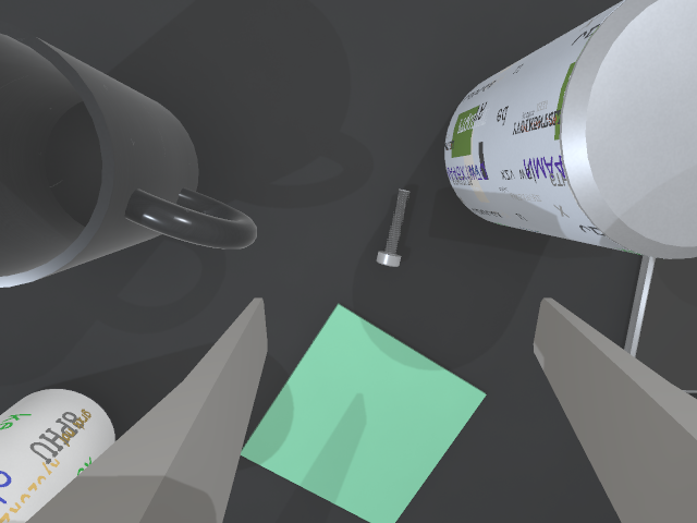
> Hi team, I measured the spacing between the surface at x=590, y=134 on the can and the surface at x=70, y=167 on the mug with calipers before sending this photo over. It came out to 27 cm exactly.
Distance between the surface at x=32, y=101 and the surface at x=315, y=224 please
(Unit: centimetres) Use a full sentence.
Going straight from the surface at x=32, y=101 to the surface at x=315, y=224 covers 16.2 cm.
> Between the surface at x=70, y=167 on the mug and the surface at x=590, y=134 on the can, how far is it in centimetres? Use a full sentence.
A string stretched from the surface at x=590, y=134 on the can to the surface at x=70, y=167 on the mug would measure 27 cm.
